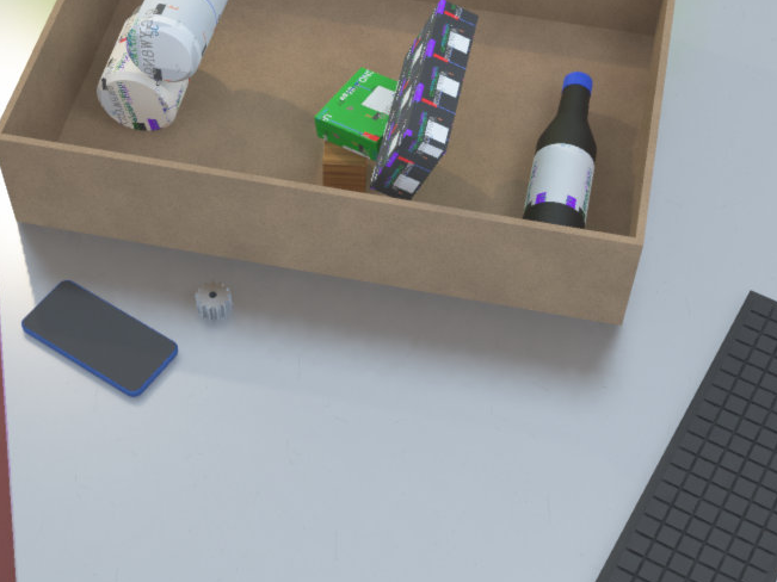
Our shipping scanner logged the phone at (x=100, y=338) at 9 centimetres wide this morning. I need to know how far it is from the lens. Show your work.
Real size = 9.0 cm (given)
Edge pixels: (81, 367), (117, 308)
Size in the image = √((117 - 81)² + (367 - 308)²) = 69 px
Focal length ≈ 1450 px
Depth = focal length · real size / size in the image = 1450 · 9.0 / 69 = 189.1 cm
